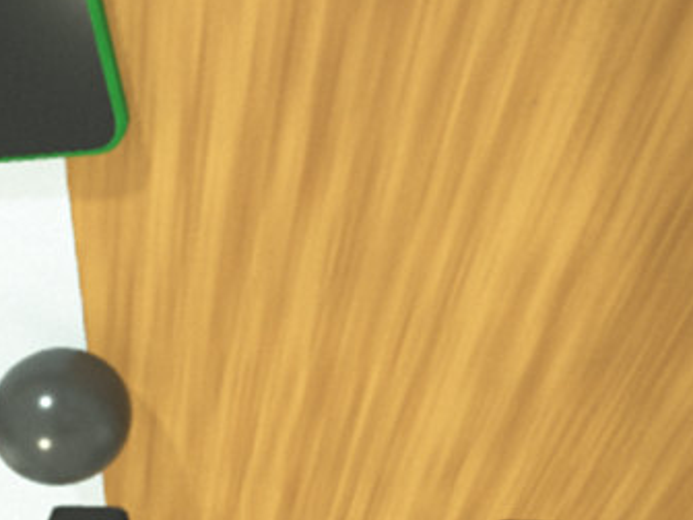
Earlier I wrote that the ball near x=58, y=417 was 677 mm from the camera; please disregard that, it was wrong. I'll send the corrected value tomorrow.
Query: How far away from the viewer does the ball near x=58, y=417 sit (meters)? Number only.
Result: 0.208
